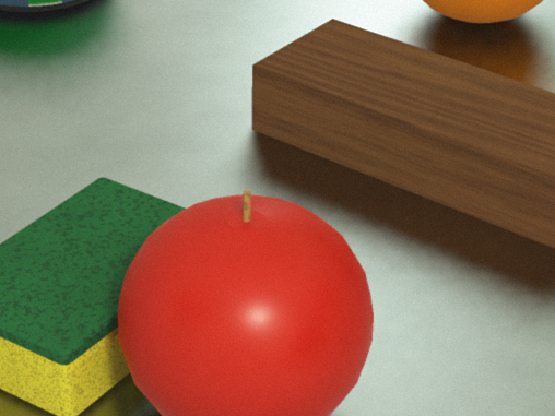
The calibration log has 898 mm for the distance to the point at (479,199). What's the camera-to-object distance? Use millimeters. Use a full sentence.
The depth of the point at (479,199) is 898 mm.

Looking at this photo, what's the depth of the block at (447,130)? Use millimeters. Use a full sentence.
The block at (447,130) has a depth from the camera of 899 mm.

